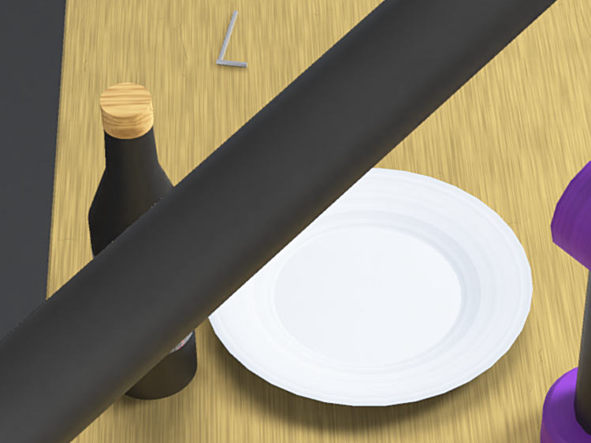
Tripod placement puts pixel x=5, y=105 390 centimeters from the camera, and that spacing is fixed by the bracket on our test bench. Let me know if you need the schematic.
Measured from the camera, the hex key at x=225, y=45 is 220 centimeters away.
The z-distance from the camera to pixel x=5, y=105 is 390 centimeters.
